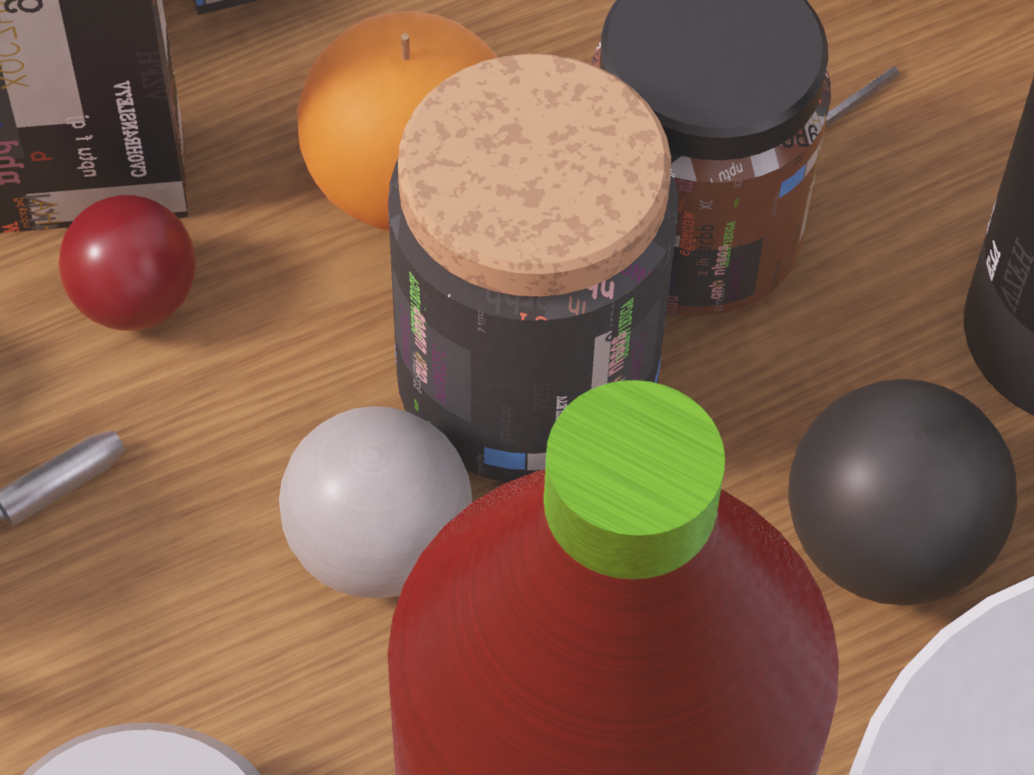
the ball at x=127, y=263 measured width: 42mm.
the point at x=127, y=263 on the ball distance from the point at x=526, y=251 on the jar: 153mm.
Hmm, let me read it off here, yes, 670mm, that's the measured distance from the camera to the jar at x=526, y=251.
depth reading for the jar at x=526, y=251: 670mm.
